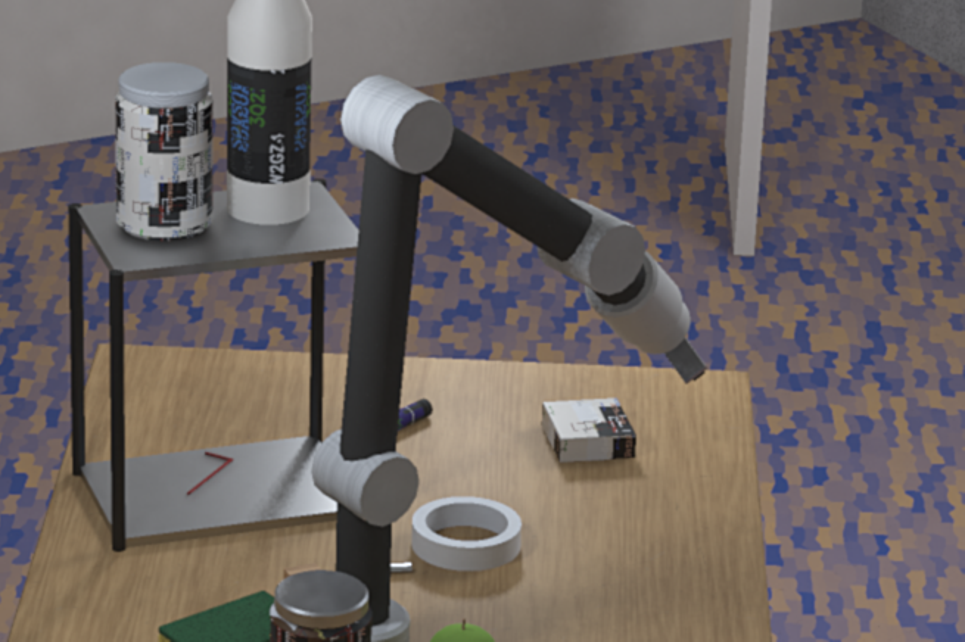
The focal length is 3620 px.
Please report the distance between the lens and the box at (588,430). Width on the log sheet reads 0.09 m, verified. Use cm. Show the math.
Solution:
Physical span = 9.0 cm (your figure)
Endpoints: (546, 432), (631, 427)
Apparent span = sqrt((631 - 546)^2 + (432 - 427)^2) = 85 px
Depth = focal length * physical span / apparent span = 3620 * 9.0 / 85 = 383.3 cm
